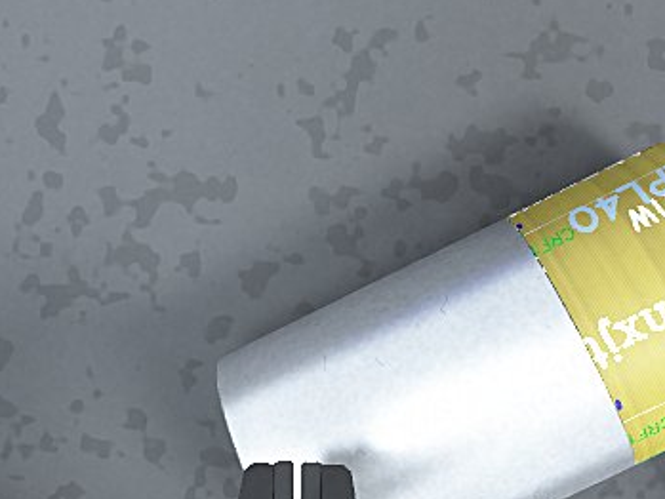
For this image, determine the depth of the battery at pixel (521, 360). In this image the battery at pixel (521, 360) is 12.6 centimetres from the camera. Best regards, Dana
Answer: 12.6 centimetres
